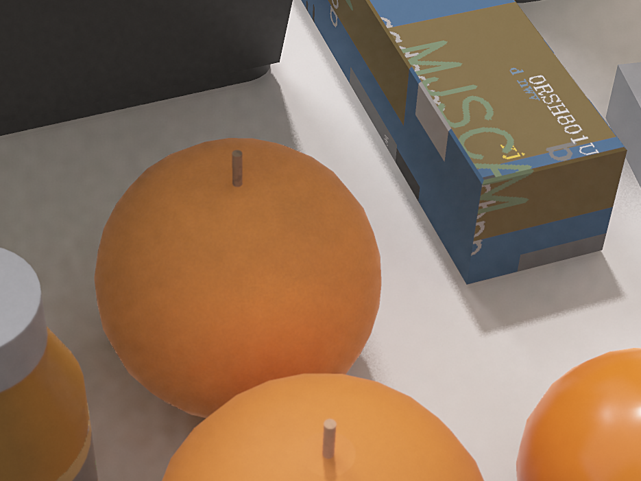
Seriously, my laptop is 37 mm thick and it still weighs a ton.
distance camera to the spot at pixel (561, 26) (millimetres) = 520
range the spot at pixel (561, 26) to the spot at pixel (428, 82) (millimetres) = 110
